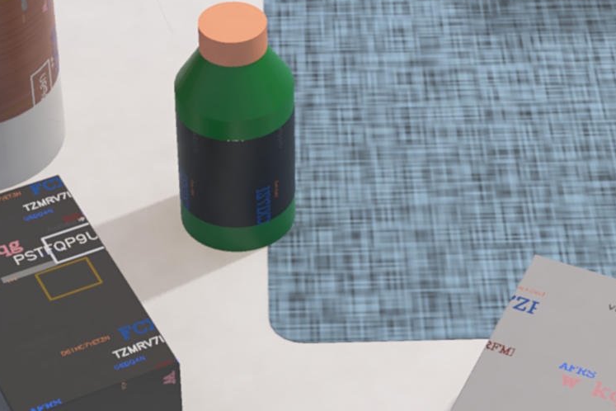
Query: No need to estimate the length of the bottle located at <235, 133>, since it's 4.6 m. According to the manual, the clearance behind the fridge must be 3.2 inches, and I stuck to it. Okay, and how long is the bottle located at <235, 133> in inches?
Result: It looks closer to 4.6 inches, so I'd double-check that 4.6 m.
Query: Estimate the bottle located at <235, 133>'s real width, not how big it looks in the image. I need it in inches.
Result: 2.1 inches
